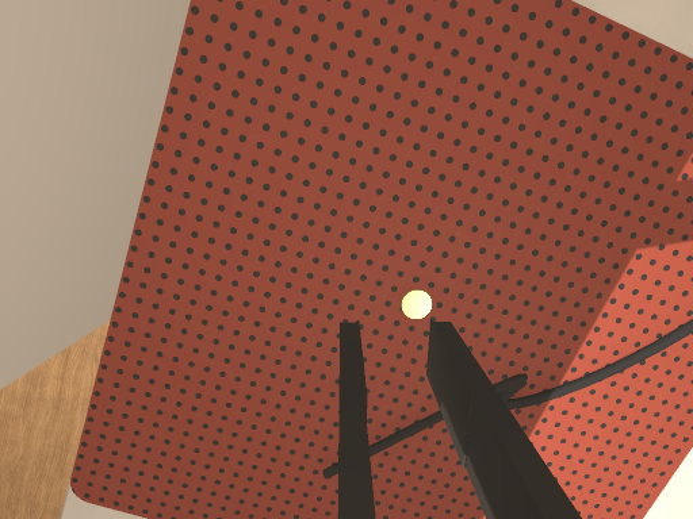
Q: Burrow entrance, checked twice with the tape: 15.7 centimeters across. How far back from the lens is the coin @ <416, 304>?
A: 22.1 centimeters
